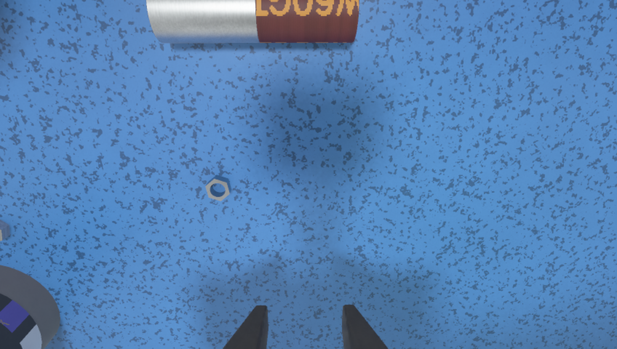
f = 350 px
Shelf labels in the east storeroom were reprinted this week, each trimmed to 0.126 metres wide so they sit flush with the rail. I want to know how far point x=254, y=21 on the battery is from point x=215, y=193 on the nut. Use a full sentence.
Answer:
From point x=254, y=21 on the battery to point x=215, y=193 on the nut it is 0.077 metres.
